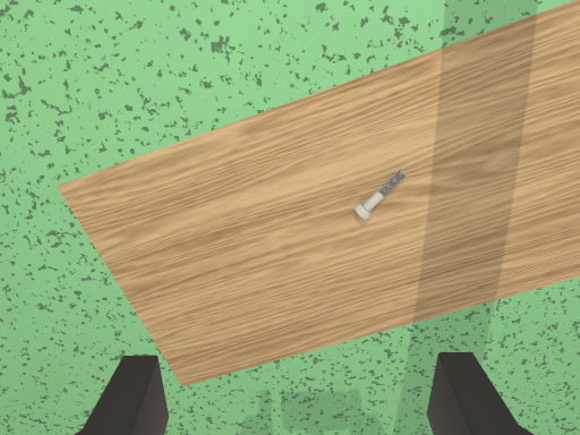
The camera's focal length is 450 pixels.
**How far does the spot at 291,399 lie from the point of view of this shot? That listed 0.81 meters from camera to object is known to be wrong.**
Somewhere near 0.505 meters.

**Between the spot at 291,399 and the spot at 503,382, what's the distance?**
It comes to 0.236 meters.

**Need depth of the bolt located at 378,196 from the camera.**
0.383 meters.

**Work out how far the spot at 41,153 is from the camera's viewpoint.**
Its depth is about 0.376 meters.

